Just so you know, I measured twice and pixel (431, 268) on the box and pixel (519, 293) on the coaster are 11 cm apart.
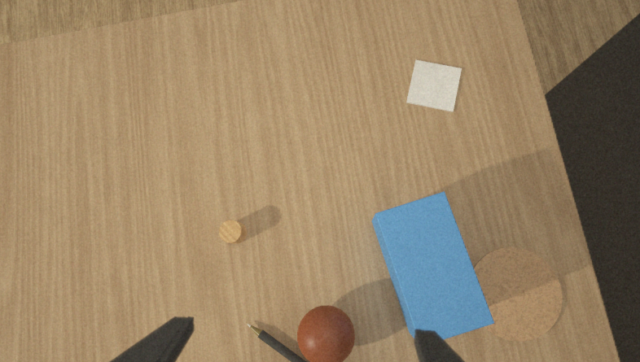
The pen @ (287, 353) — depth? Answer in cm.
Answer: Approx. 36.7 cm
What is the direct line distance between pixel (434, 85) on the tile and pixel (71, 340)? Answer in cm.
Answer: Approx. 43.2 cm
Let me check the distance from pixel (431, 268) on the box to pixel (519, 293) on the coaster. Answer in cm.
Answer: 11 cm
